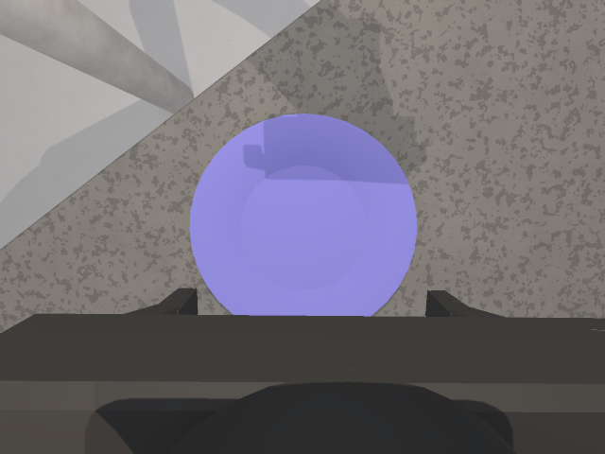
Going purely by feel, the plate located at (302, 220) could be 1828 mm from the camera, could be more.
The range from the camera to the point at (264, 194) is 364 mm.
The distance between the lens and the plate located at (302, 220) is 369 mm.
